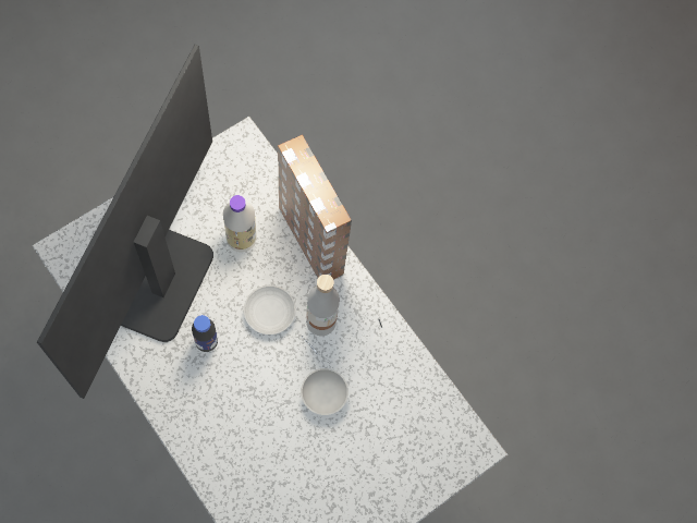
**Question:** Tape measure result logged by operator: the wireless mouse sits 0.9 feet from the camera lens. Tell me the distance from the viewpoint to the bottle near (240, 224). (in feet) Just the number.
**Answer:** 6.5

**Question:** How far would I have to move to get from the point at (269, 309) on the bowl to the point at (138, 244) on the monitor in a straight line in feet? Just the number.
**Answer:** 1.2

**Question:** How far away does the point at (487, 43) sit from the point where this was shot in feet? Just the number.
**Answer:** 10.3

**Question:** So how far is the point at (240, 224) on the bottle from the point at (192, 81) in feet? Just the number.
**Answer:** 1

